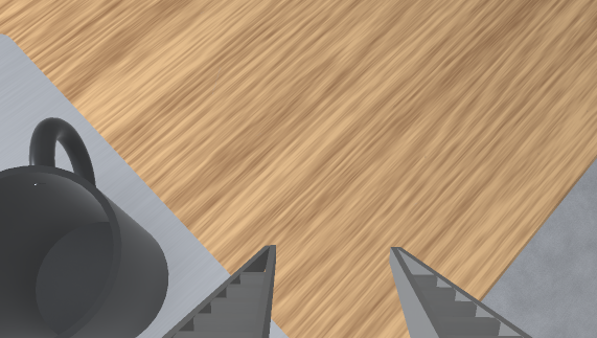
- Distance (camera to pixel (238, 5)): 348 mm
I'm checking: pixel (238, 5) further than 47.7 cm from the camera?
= no
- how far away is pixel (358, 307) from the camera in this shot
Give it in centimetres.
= 28.1
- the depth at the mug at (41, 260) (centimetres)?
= 27.3
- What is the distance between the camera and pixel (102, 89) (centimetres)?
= 32
